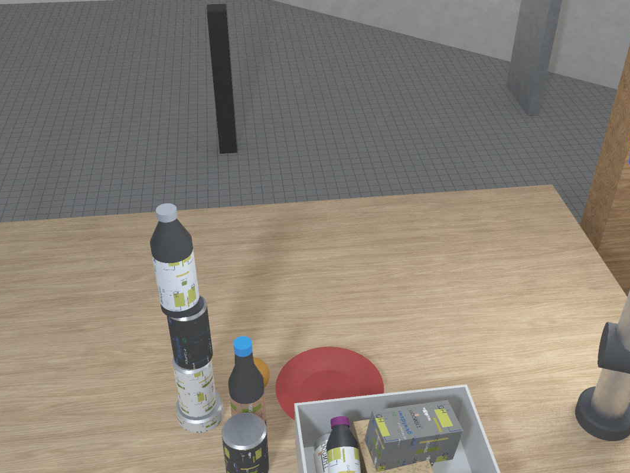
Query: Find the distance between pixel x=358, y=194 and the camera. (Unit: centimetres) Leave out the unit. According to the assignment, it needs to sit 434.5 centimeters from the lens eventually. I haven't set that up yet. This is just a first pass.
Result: 330.8
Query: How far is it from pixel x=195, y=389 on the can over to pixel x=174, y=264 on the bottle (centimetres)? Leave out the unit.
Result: 27.8
